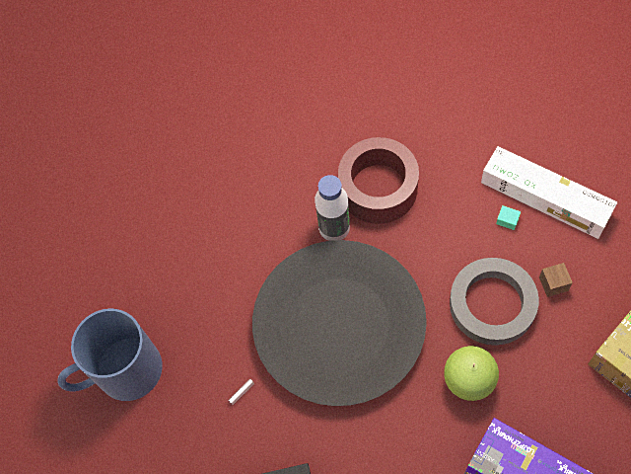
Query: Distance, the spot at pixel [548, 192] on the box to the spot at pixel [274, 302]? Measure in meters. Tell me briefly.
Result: Roughly 0.4 metres.
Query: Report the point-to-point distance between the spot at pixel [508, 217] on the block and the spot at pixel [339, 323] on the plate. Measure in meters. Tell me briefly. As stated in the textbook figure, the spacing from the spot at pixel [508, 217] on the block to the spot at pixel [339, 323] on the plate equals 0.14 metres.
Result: Using the given value, 0.14 metres.
